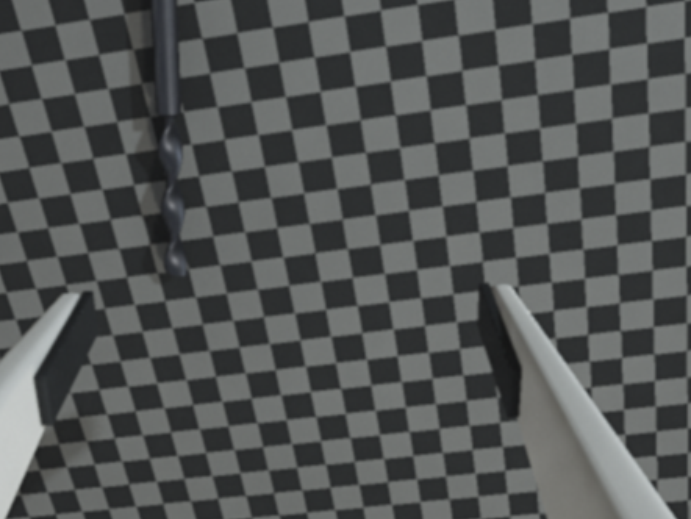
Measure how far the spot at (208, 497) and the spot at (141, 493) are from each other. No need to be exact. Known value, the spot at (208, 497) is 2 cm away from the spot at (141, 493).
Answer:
I get 2 cm.
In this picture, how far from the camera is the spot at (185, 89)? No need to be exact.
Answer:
20 cm from the camera.
